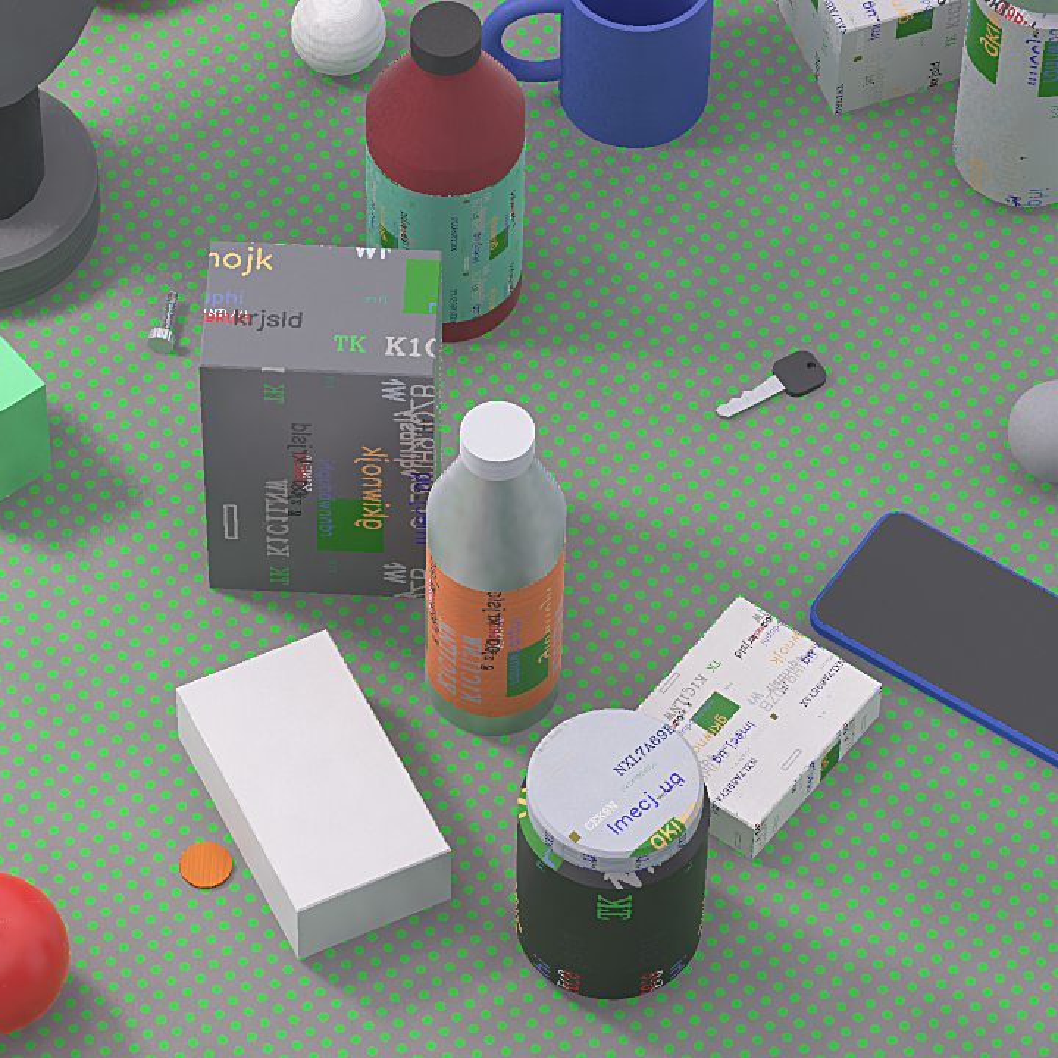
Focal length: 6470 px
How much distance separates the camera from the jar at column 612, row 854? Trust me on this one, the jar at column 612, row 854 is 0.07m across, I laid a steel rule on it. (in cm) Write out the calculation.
True size ≈ 7.0 cm (from the question)
Opposite edges: (518, 851), (706, 856)
Apparent size = √((706 − 518)² + (856 − 851)²) = 188 px
Distance = focal length × true size ÷ apparent size = 6470 × 7.0 ÷ 188 = 240.9 cm
